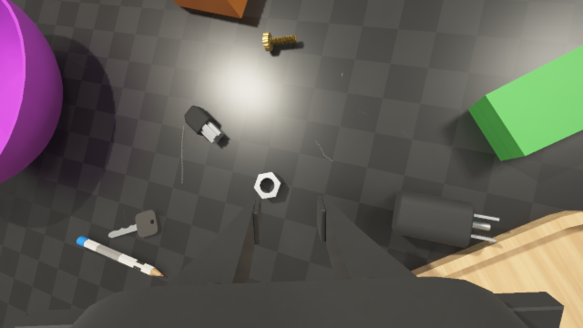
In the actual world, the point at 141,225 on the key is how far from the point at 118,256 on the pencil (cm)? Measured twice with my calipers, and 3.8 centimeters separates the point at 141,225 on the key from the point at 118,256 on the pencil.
The 3D distance between the point at 141,225 on the key and the point at 118,256 on the pencil comes to 3.8 centimeters.

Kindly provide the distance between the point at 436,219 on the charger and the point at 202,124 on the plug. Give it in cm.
Measured point to point, the point at 436,219 on the charger and the point at 202,124 on the plug are 20.8 centimeters apart.

